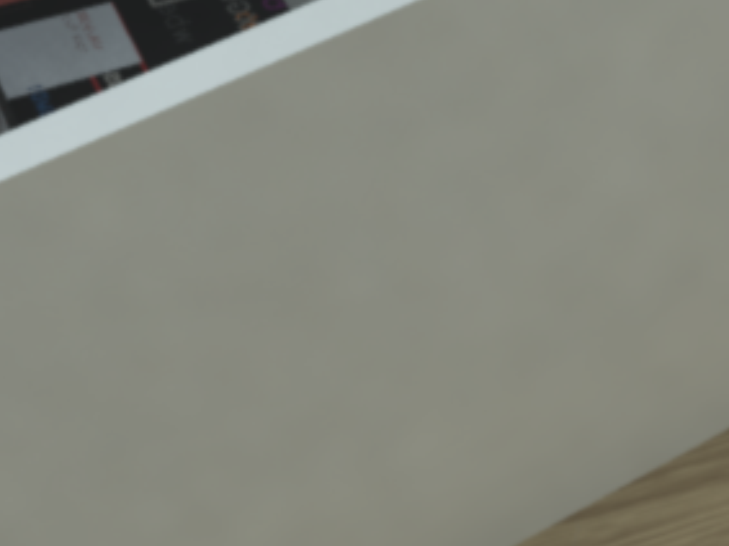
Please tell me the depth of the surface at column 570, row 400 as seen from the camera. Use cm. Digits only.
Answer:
26.4
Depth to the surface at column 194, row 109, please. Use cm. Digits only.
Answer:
13.8
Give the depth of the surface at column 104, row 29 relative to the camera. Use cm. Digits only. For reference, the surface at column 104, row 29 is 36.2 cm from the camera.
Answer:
36.2
